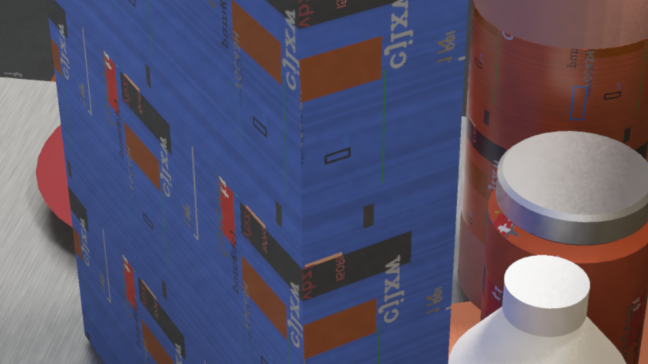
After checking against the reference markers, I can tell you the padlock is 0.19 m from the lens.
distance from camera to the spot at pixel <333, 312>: 0.5 m.
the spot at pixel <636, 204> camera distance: 0.61 m.
